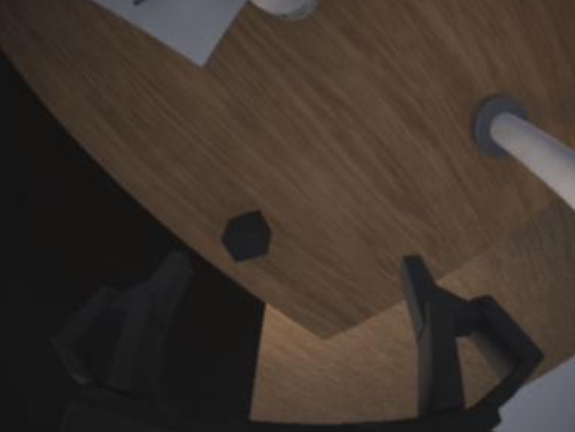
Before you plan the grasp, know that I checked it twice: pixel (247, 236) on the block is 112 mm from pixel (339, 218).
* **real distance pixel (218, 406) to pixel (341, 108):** 529 mm
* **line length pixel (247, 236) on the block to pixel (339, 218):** 112 mm
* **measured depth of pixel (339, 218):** 356 mm
